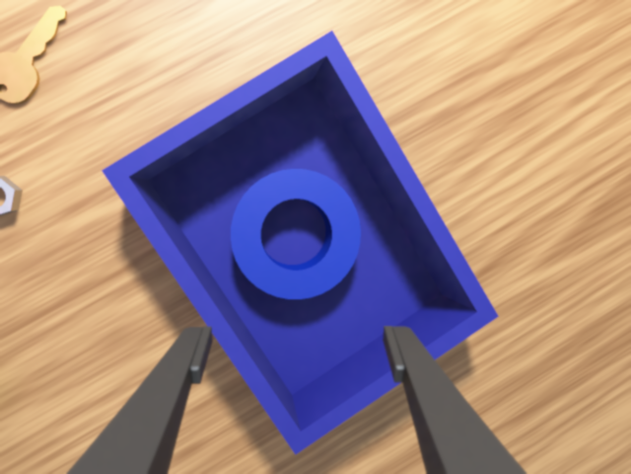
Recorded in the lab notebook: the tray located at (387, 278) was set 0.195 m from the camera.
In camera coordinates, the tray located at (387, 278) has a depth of 0.195 m.
